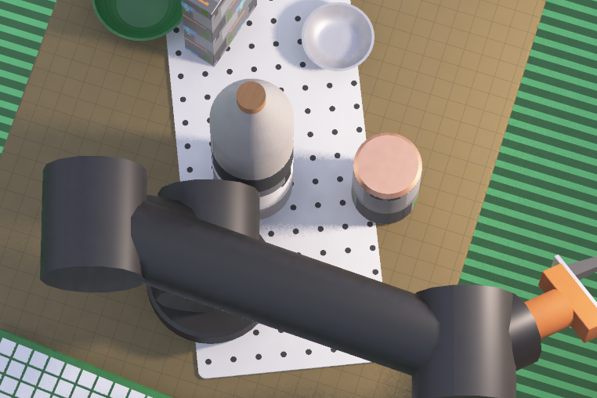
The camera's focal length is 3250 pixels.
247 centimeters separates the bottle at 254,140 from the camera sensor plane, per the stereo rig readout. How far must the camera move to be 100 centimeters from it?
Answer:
147 centimeters
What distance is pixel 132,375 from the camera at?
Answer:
261 centimeters
